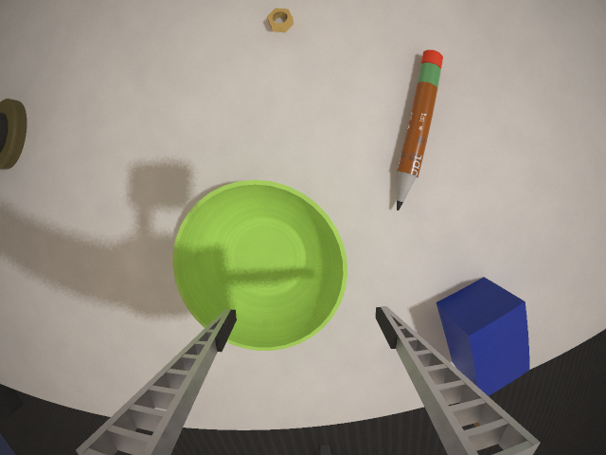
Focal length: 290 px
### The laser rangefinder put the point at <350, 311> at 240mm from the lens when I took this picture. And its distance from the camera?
240mm

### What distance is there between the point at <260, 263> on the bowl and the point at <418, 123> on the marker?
~164mm

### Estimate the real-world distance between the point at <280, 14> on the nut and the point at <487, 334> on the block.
~296mm

